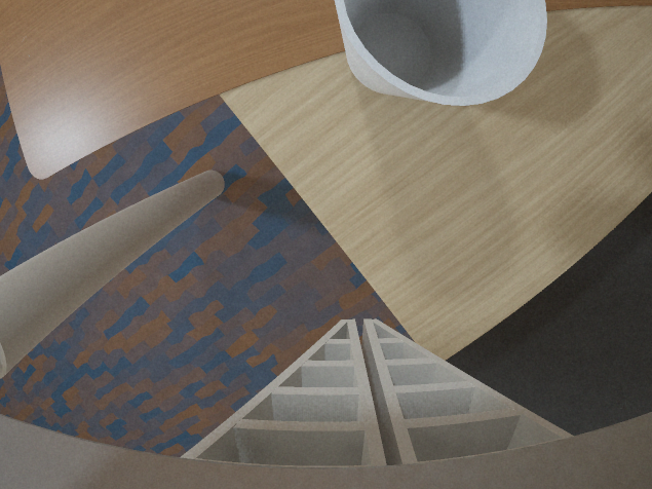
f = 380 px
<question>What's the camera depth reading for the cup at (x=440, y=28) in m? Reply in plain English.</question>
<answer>The distance between the lens and the cup at (x=440, y=28) is 0.186 m.</answer>
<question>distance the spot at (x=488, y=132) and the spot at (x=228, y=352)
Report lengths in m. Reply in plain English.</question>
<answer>In the real scene, the spot at (x=488, y=132) and the spot at (x=228, y=352) are separated by 1.331 m, point to point.</answer>
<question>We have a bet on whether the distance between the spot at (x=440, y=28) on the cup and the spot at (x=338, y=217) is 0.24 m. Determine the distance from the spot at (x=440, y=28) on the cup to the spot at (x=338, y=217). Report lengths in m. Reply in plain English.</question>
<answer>As the crow flies, the spot at (x=440, y=28) on the cup to the spot at (x=338, y=217) is 0.135 m.</answer>
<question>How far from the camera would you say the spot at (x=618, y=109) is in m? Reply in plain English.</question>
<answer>The distance between the lens and the spot at (x=618, y=109) is 0.224 m.</answer>
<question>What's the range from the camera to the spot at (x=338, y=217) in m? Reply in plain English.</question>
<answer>The camera is separated from the spot at (x=338, y=217) by 0.248 m.</answer>
